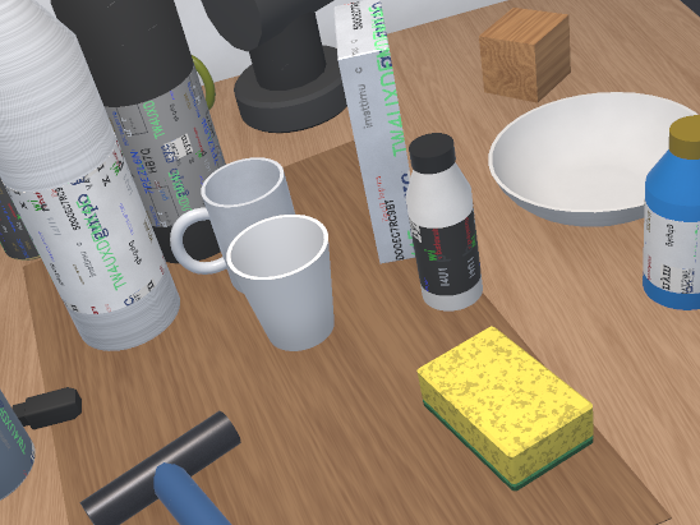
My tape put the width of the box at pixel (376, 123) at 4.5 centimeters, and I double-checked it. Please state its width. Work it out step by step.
True span ≈ 4.5 cm (given)
So the width is 4.5 cm.
